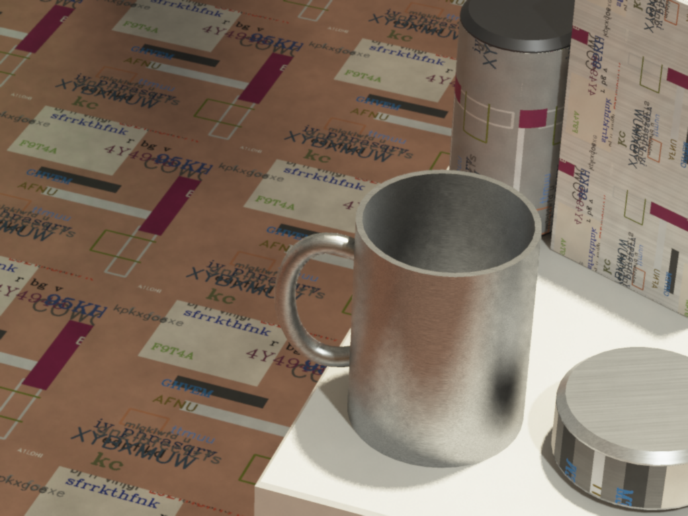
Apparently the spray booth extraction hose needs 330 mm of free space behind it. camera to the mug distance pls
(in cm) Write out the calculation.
Physical size ≈ 12.1 cm
Opposite edges: (275, 302), (532, 327)
Size in the image = √((532 − 275)² + (327 − 302)²) = 258 px
Focal length ≈ 2570 px
Depth = focal length × physical size / size in the image = 2570 × 12.1 / 258 = 120.5 cm
